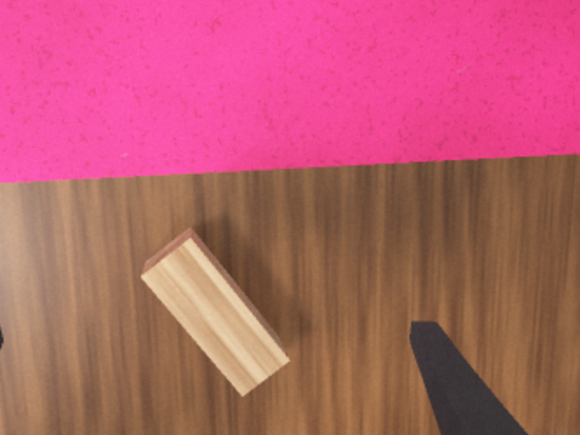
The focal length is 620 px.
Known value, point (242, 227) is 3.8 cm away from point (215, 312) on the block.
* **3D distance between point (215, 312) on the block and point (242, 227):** 3.8 cm.
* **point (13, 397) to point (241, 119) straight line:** 13.4 cm.
